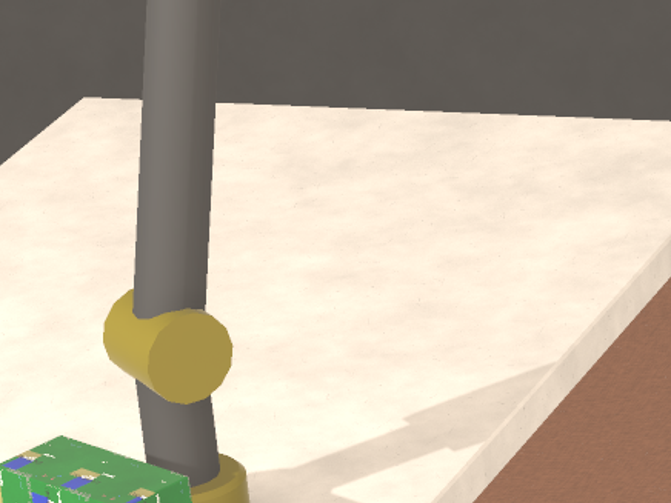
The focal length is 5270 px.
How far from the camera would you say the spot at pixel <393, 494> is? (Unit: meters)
3.43m, roughly.
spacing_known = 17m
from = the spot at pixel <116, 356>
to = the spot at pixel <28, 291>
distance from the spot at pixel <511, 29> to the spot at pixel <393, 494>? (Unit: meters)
Around 2.99m.
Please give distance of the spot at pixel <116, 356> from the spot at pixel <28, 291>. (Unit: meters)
17m can't be right. It looks like about 0.47m.
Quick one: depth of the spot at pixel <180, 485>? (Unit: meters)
The depth is 3.29m.
